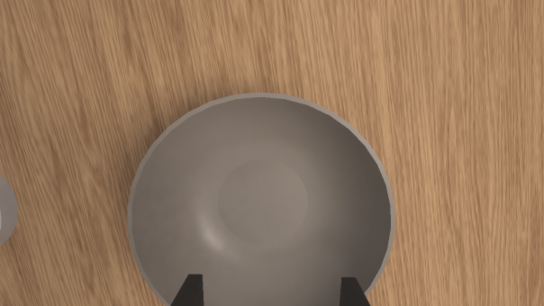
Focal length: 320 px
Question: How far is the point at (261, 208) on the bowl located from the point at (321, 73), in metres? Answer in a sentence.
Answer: As the crow flies, the point at (261, 208) on the bowl to the point at (321, 73) is 0.12 m.

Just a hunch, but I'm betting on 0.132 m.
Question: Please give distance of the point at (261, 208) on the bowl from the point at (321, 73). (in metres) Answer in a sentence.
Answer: The straight-line distance between the point at (261, 208) on the bowl and the point at (321, 73) is 0.12 m.

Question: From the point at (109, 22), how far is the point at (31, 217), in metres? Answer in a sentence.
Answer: Taking depth into account, the point at (109, 22) and the point at (31, 217) are 0.177 m apart.

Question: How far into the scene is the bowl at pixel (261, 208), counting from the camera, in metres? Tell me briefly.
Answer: The bowl at pixel (261, 208) sits 0.268 m from the camera.

